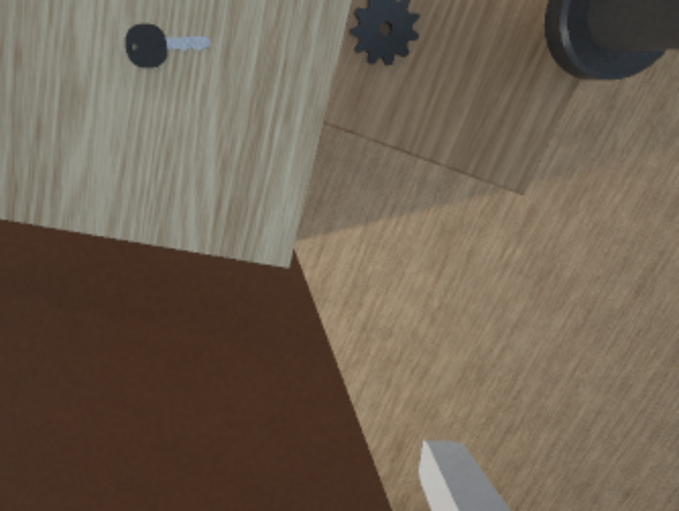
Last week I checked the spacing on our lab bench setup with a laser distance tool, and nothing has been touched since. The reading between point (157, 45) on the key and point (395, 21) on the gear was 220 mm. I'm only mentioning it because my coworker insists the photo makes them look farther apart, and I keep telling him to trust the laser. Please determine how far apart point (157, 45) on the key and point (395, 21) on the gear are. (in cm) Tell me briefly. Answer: 22 cm, as you mentioned.
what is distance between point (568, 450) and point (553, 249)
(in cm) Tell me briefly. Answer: 94.3 cm
